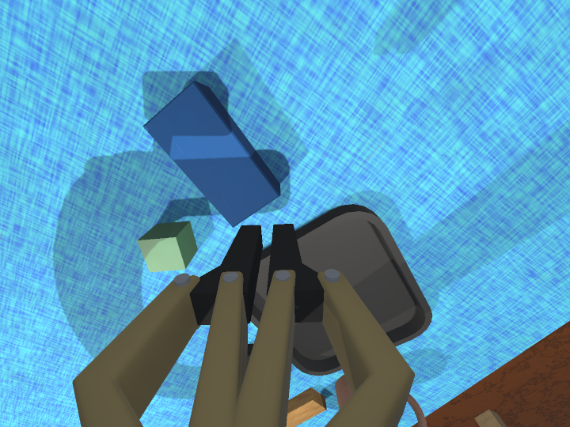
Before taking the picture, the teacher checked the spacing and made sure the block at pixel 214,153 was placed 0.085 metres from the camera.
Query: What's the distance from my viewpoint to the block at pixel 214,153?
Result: 0.085 metres
